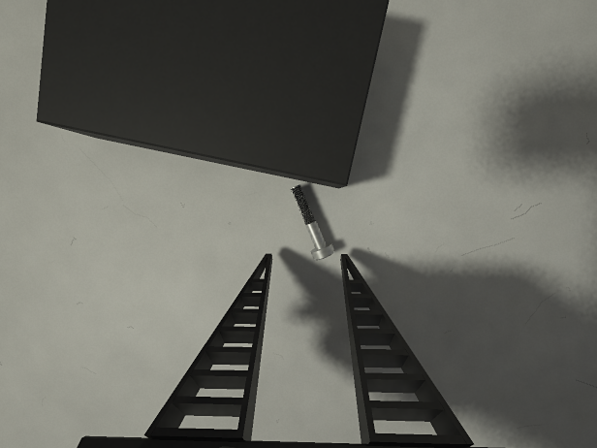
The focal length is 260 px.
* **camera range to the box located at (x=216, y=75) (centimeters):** 9.9
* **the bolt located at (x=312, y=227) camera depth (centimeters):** 12.7
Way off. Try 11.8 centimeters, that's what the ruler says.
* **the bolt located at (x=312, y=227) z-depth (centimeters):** 11.8
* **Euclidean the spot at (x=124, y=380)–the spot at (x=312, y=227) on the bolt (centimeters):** 13.1
